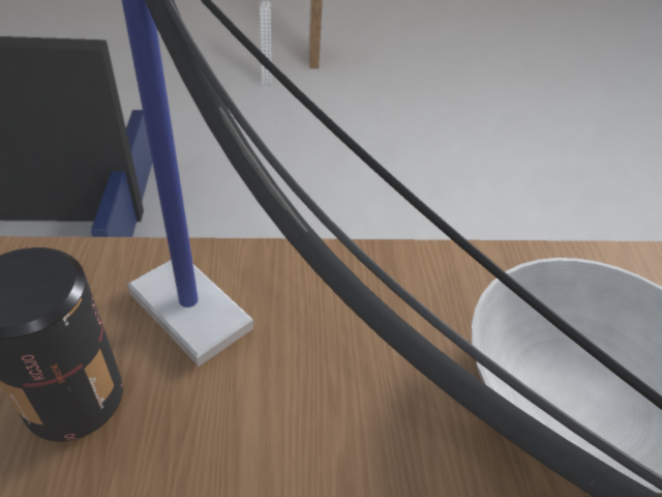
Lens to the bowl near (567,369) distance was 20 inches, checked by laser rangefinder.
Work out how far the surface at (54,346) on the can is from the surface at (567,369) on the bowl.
approximately 16.1 inches
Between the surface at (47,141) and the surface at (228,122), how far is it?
approximately 70 inches
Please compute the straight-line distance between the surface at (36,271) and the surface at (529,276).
approximately 15.4 inches
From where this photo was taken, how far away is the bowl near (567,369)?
20 inches
